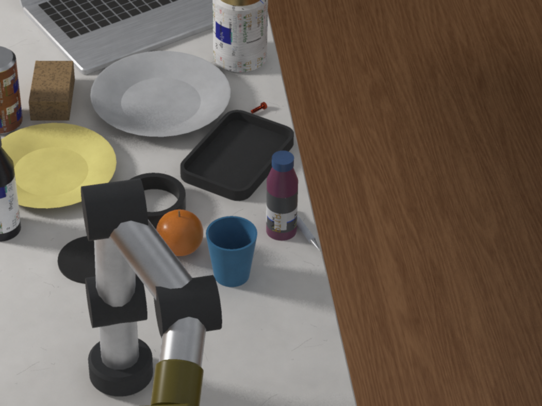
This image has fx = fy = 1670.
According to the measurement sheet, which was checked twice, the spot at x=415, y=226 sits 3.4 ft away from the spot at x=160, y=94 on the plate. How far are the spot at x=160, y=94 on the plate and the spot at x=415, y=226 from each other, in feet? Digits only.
3.4

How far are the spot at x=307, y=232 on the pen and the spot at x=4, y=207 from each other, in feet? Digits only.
1.4

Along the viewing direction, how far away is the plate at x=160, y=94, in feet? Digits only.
8.4

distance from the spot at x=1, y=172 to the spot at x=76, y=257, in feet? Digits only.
0.5

